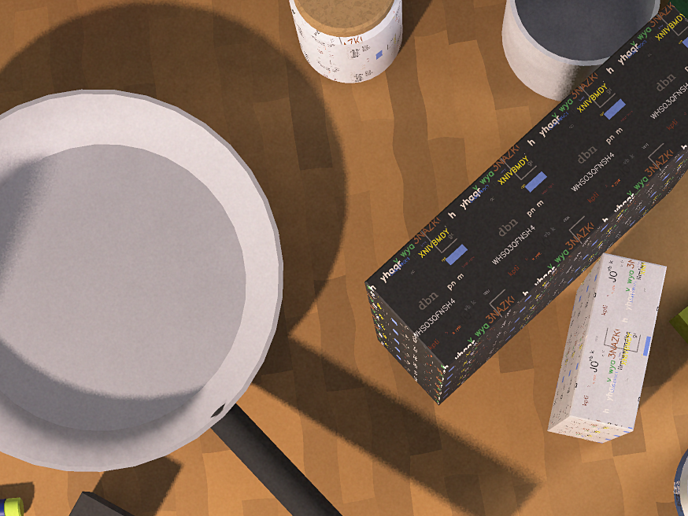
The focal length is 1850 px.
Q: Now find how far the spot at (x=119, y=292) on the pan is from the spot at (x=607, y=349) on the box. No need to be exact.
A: Around 0.34 m, point to point.
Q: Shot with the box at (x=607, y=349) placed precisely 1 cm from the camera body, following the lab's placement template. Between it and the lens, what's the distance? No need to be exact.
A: I think there's been a mix-up: it looks like 1 m, not 1 cm.
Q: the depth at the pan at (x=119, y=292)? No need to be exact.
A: Estimated at 1.19 m.
